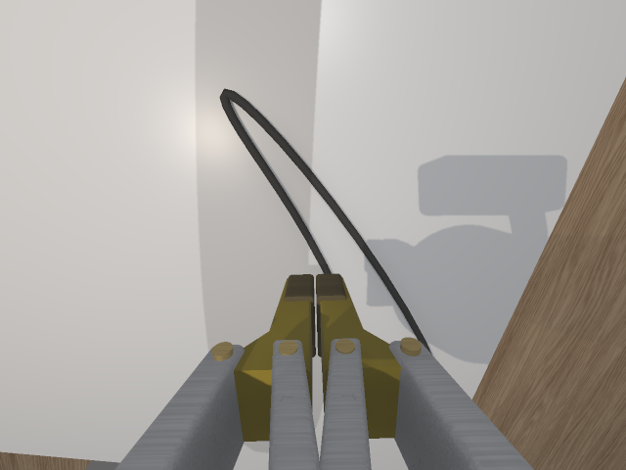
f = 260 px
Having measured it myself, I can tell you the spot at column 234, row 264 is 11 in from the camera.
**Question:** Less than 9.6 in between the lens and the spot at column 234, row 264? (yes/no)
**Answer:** no

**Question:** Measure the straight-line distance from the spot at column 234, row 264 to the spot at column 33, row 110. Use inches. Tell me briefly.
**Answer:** 8.6 in

